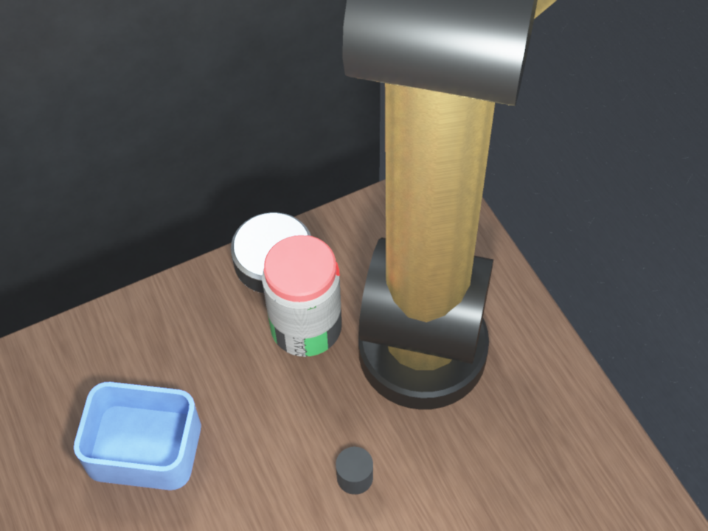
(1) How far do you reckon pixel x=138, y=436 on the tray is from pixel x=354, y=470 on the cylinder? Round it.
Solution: Around 22 centimeters
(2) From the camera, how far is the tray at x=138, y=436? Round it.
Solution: Around 105 centimeters
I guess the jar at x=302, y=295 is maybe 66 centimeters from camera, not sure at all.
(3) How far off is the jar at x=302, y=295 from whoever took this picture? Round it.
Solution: Around 100 centimeters
